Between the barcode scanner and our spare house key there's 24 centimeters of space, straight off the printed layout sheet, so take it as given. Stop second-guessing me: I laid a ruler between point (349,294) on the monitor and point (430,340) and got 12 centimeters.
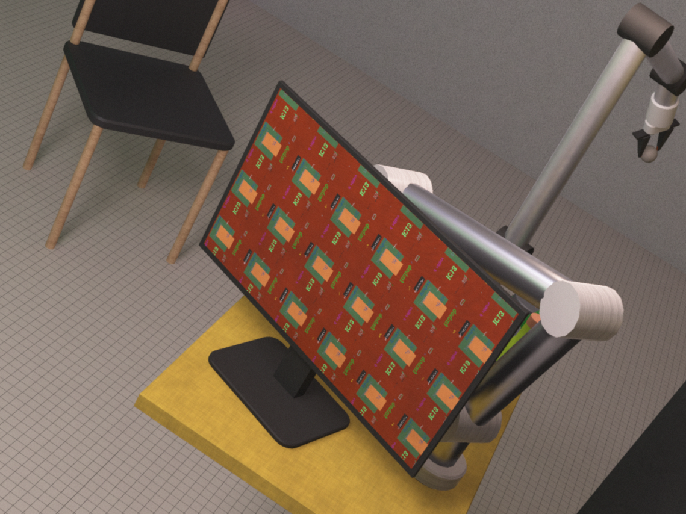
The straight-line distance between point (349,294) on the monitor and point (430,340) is 12 centimeters.
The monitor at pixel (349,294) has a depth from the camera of 132 centimeters.
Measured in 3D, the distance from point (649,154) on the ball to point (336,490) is 90 centimeters.
